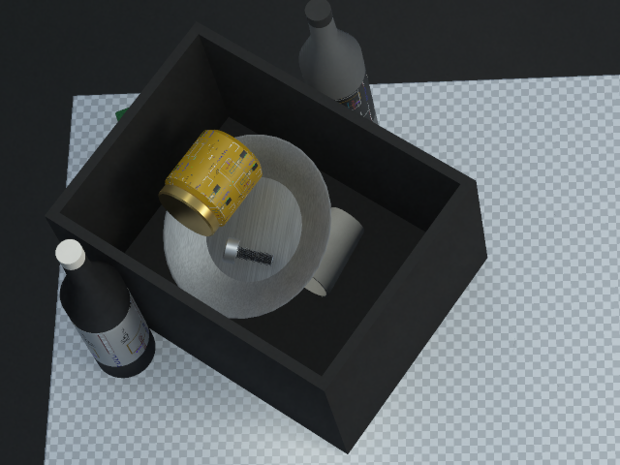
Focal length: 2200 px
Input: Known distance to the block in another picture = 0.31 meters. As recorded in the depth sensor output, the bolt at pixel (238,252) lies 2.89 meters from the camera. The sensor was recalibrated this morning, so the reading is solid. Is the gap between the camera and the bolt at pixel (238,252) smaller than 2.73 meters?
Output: No
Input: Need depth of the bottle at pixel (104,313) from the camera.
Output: 2.8 meters
